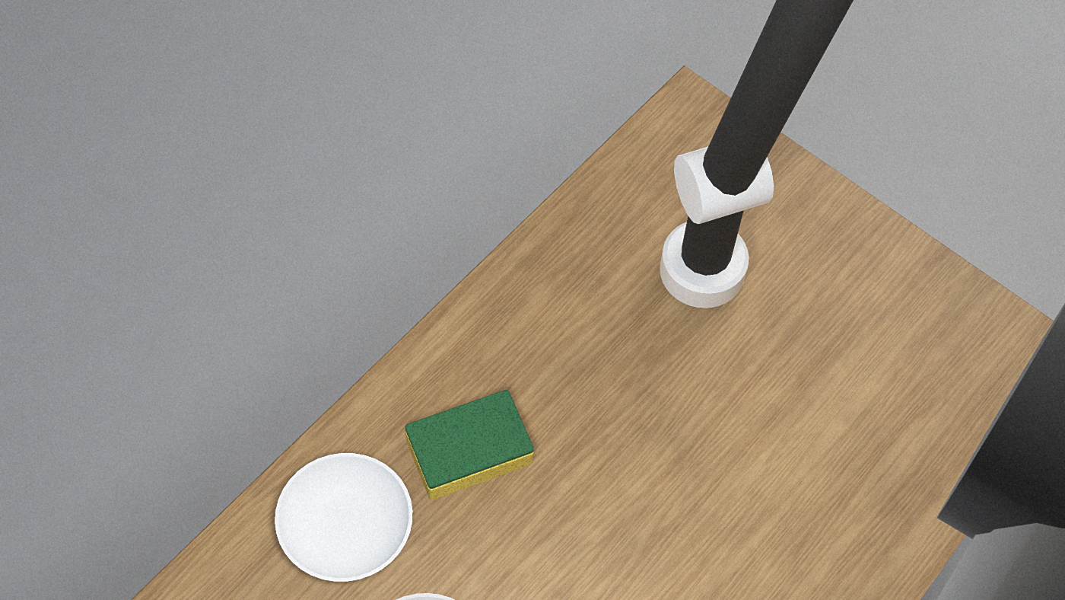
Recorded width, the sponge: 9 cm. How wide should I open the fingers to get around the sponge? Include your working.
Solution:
Actual size = 9.0 cm (given)
There's nothing to calculate: the width is 9.0 cm.
